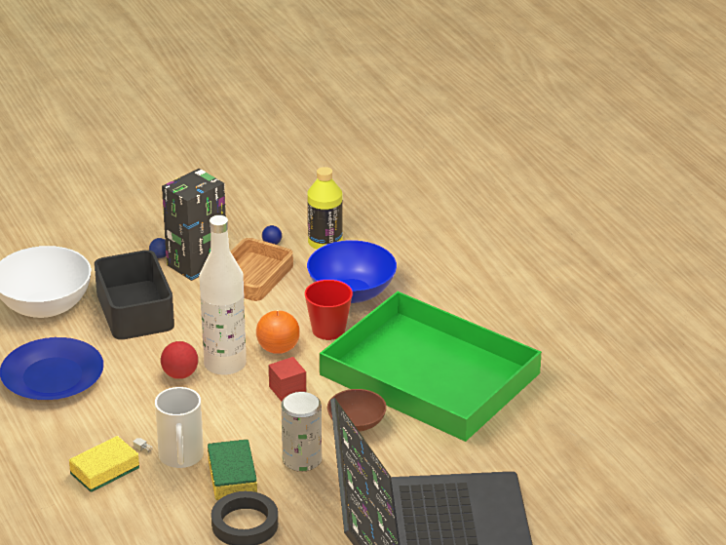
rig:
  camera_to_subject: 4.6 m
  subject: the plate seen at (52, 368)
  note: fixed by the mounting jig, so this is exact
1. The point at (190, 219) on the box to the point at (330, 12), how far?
approx. 1.51 m
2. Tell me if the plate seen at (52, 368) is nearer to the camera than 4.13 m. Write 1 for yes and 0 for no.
0
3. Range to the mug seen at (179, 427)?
approx. 4.23 m
